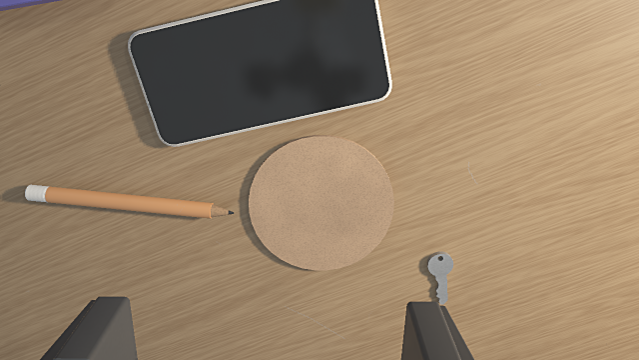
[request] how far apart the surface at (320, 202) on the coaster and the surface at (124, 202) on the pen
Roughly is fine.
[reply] roughly 13 cm
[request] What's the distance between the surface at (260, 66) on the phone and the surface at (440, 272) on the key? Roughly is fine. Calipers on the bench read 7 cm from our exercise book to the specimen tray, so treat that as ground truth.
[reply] roughly 19 cm
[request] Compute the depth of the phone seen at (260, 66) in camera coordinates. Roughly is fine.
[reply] roughly 29 cm
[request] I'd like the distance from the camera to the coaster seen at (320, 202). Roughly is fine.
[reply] roughly 33 cm
